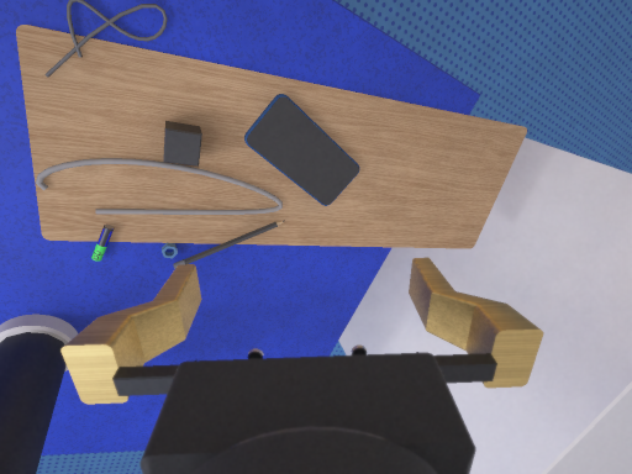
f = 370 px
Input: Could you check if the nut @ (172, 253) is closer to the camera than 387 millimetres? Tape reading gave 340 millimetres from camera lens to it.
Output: yes
